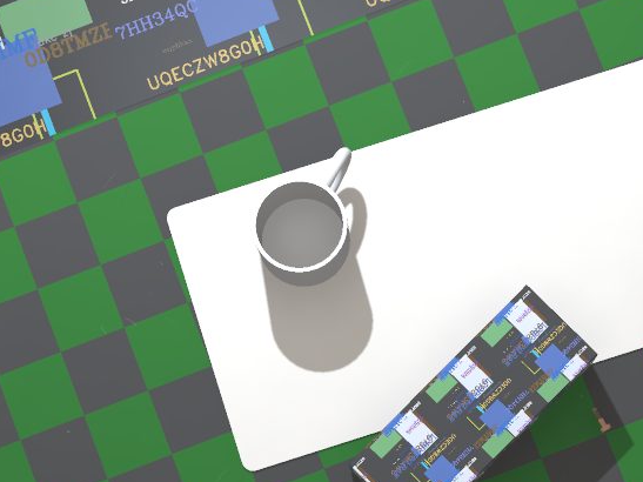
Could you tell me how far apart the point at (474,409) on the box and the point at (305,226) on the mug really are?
roughly 0.2 metres
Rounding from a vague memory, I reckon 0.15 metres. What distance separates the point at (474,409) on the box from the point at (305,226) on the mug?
About 0.2 metres, straight-line.
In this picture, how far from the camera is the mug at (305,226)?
Looks like 2 metres.
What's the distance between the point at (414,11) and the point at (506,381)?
Looks like 0.31 metres.
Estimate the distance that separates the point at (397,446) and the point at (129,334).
I'd say 0.23 metres.
